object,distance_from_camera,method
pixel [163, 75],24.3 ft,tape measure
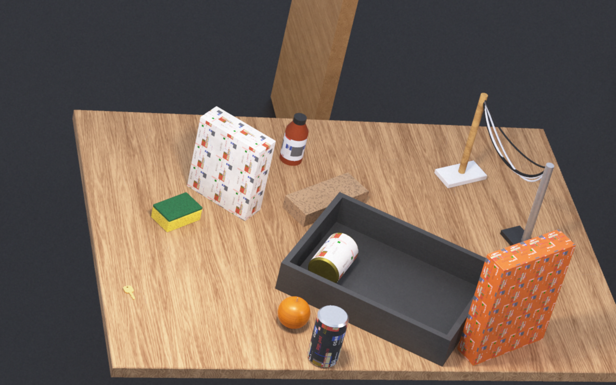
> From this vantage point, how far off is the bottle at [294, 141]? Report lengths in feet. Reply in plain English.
That's 18 ft.
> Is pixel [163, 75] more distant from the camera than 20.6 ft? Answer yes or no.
Yes
